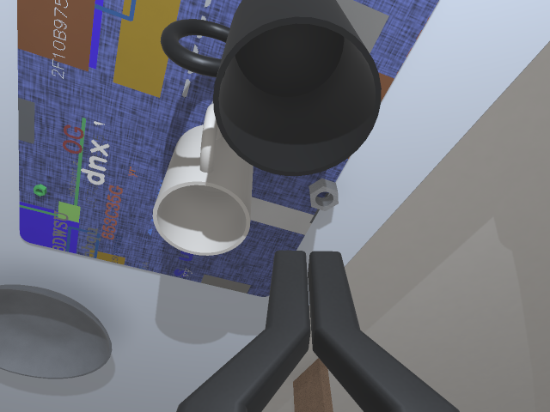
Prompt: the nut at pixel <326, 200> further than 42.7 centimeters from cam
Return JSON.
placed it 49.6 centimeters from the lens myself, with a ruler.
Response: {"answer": true}

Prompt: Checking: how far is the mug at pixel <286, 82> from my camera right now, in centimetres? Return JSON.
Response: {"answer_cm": 40.6}

